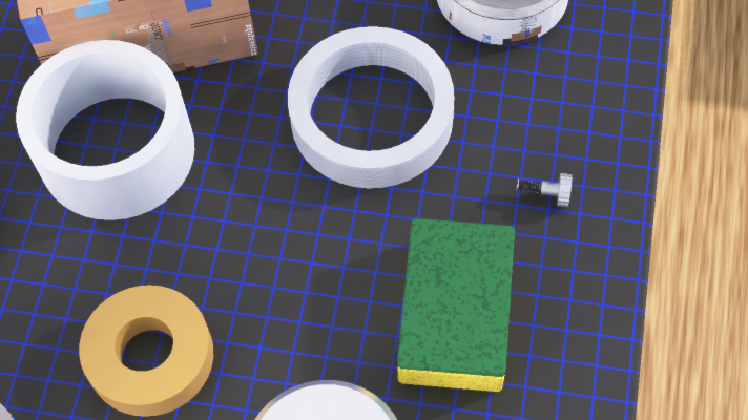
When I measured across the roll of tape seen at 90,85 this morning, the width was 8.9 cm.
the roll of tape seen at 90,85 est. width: 8.9 cm
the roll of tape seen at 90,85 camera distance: 73.9 cm
